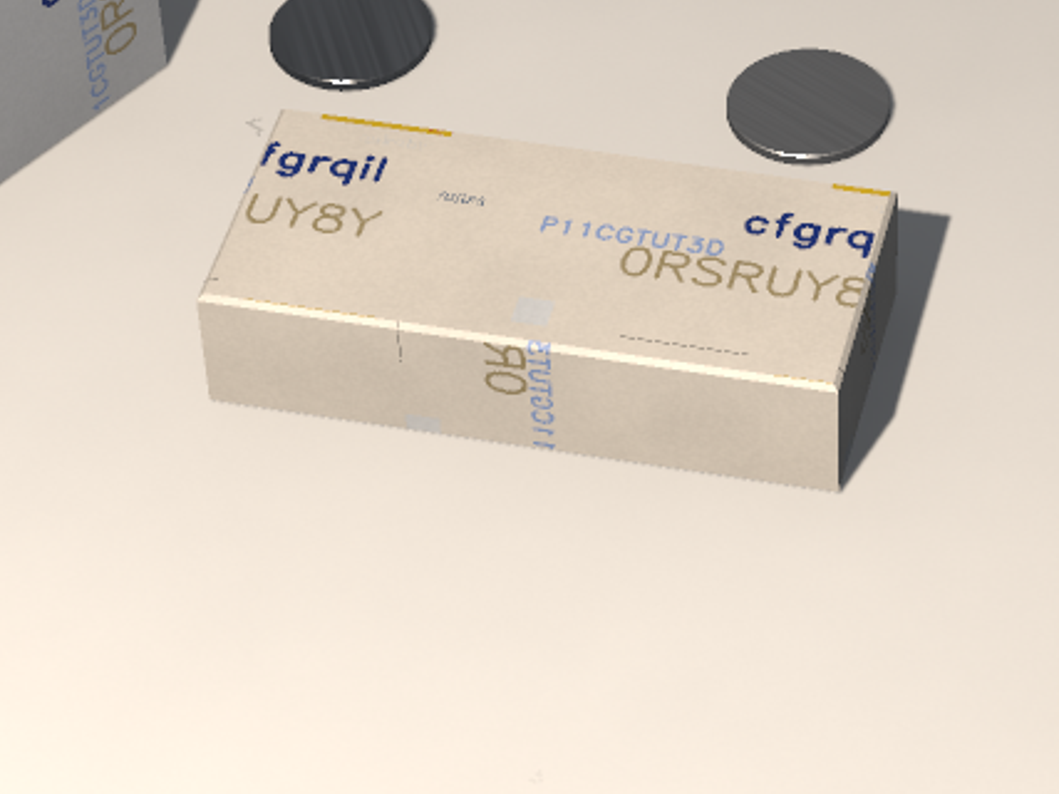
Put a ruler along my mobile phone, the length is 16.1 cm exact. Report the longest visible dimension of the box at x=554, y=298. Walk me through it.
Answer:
Distance from the camera ~ 67.3 cm
Edge pixels: (222, 247), (882, 344)
Apparent size = sqrt((882 - 222)**2 + (344 - 247)**2) = 667 px
Focal length ~ 4770 px
Real size = distance from the camera * apparent size / focal length = 67.3 * 667 / 4770 = 9.4 cm
